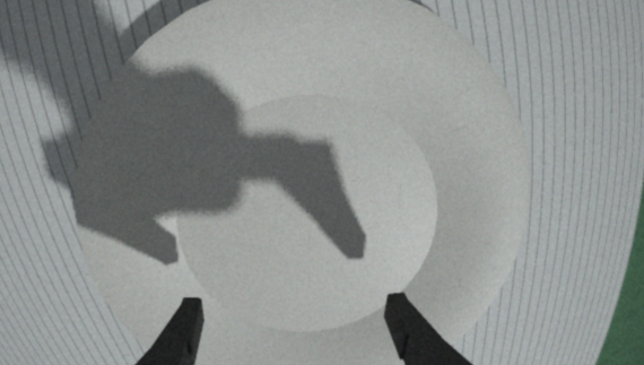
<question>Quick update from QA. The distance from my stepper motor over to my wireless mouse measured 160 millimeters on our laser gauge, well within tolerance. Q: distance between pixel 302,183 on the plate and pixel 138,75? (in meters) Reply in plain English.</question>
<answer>From pixel 302,183 on the plate to pixel 138,75 it is 0.089 meters.</answer>
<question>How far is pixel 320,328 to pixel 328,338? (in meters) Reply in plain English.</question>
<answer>Straight-line distance, pixel 320,328 to pixel 328,338: 0.008 meters.</answer>
